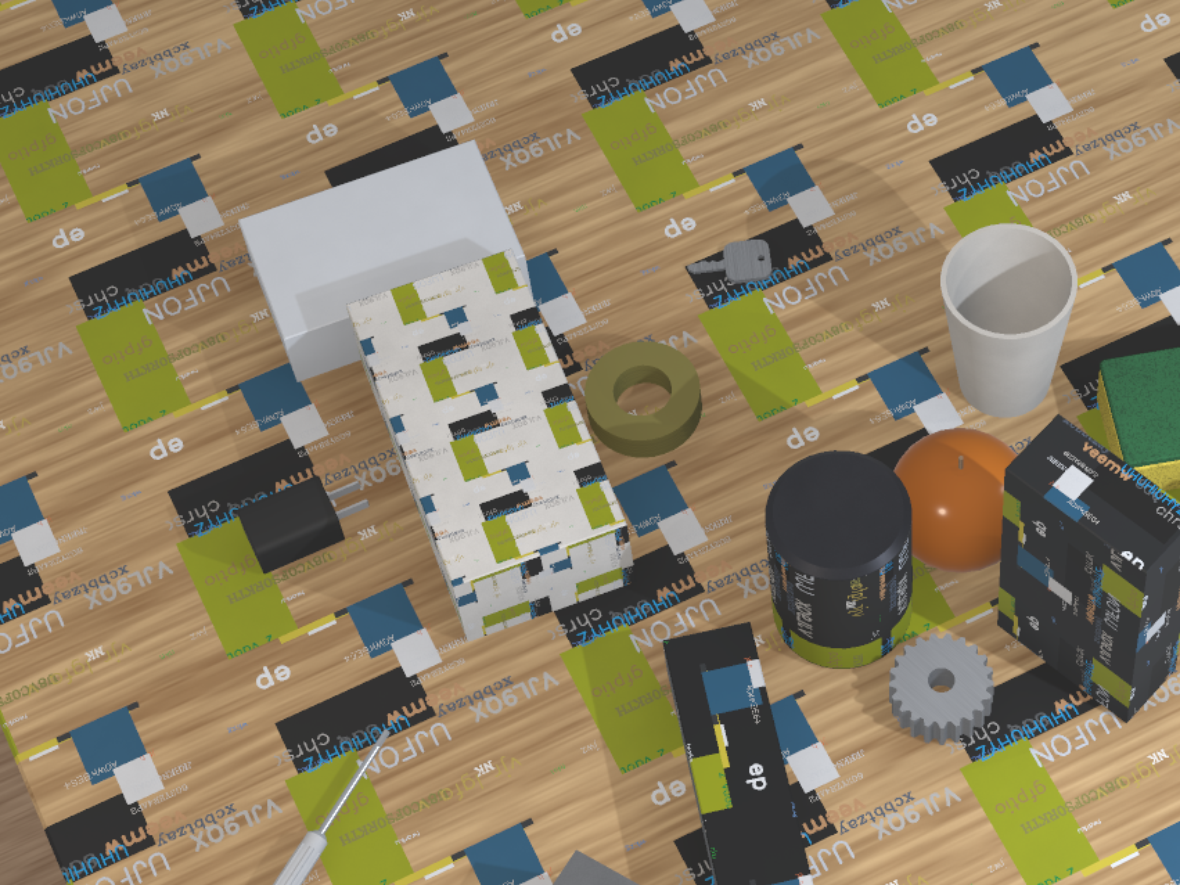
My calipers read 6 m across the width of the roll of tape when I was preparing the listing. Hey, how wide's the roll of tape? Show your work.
6 m can't be right, so I'll go by the picture.
Depth ≈ 175.5 cm
Edges: (586, 407), (700, 391)
Apparent span = √((700 − 586)² + (407 − 391)²) = 115 px
Focal length ≈ 3220 px
Actual span = depth × apparent span / focal length = 175.5 × 115 / 3220 = 6.3 cm
